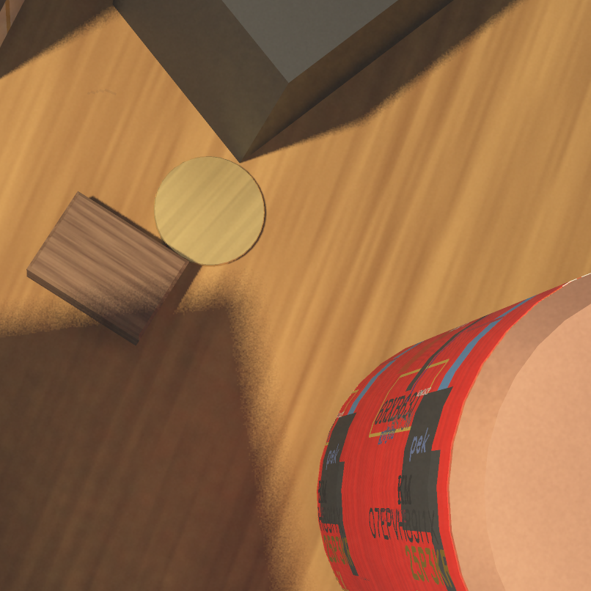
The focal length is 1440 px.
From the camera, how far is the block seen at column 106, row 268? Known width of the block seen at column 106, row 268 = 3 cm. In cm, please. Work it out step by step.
Physical size ≈ 3.0 cm (from the question)
Opposite edges: (51, 233), (162, 303)
Apparent size = √((162 − 51)² + (303 − 233)²) = 131 px
Depth = focal length × physical size / apparent size = 1440 × 3.0 / 131 = 33.0 cm
